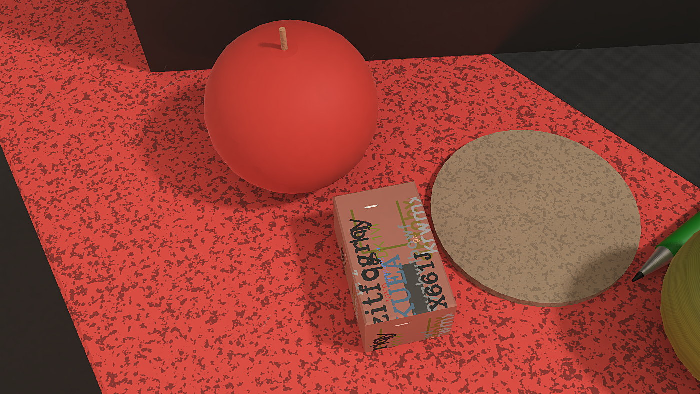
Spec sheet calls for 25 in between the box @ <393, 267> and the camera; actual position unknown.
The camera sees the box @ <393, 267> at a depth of 10.7 in.
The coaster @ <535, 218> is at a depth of 12.3 in.
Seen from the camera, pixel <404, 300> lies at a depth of 10.4 in.
